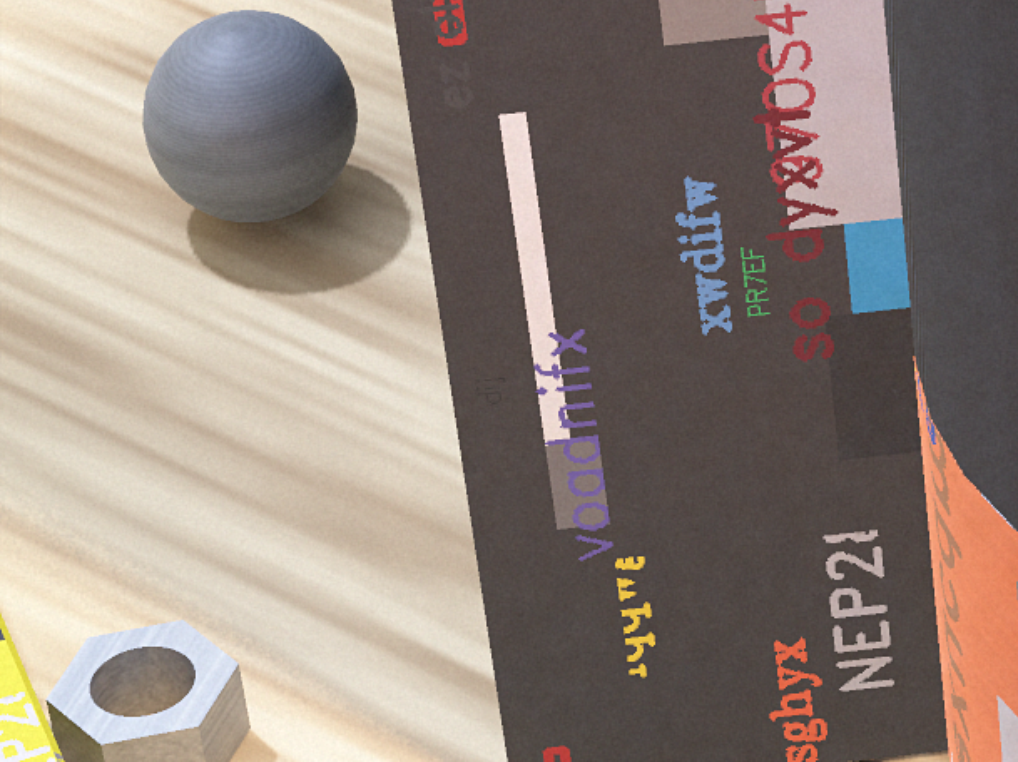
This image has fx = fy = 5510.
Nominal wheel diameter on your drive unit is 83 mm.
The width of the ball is 27 mm.
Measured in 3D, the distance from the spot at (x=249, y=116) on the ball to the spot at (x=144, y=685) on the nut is 91 mm.
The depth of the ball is 704 mm.
